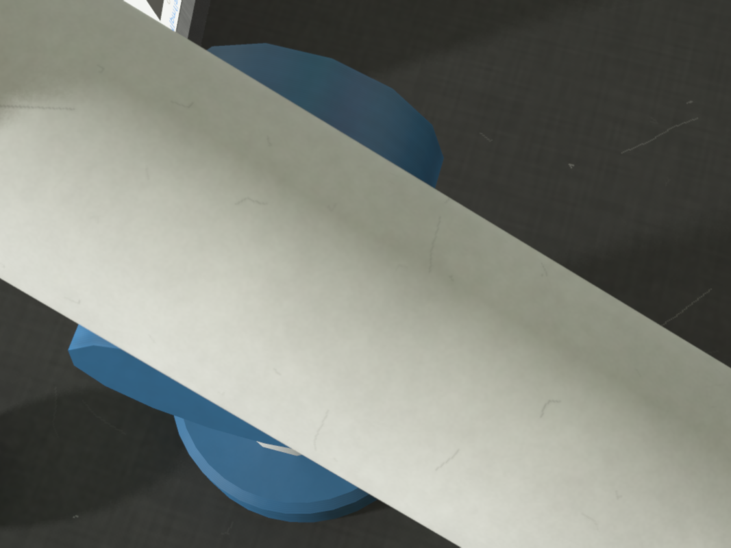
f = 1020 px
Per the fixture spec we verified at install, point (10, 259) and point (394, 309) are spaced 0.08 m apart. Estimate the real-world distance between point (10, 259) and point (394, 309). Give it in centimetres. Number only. 8
